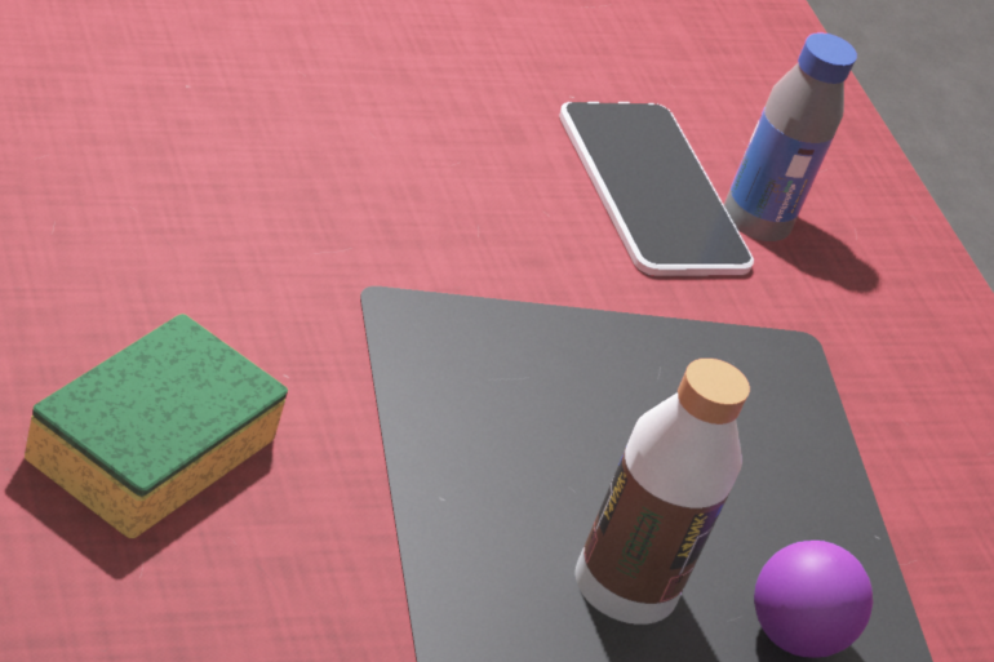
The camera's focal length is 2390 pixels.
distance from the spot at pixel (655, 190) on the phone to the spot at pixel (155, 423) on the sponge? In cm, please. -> about 41.5 centimeters
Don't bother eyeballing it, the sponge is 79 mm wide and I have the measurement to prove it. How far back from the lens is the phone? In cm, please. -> about 141.8 centimeters
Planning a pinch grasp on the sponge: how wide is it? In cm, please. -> 7.9 centimeters
